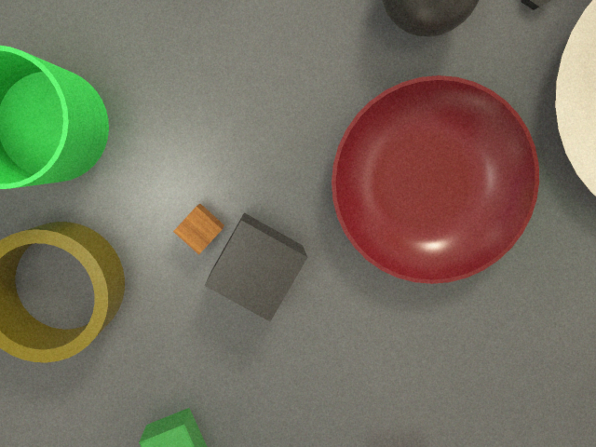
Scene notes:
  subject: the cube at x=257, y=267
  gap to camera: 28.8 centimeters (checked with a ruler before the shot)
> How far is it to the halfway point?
14.4 centimeters
